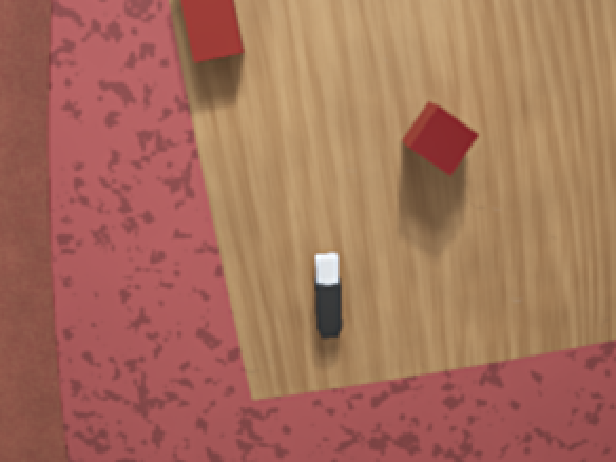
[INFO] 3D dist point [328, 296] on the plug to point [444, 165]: 4 inches
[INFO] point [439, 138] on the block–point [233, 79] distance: 5 inches
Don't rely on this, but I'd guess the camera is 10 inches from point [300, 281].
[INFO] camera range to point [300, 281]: 15 inches
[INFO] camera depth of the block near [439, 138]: 13 inches
